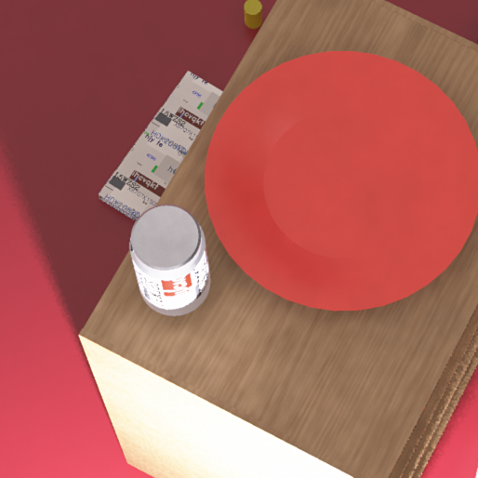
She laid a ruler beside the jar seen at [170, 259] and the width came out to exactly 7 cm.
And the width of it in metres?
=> 0.07 m
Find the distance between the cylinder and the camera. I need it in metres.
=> 2.75 m
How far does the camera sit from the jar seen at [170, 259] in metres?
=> 1.87 m
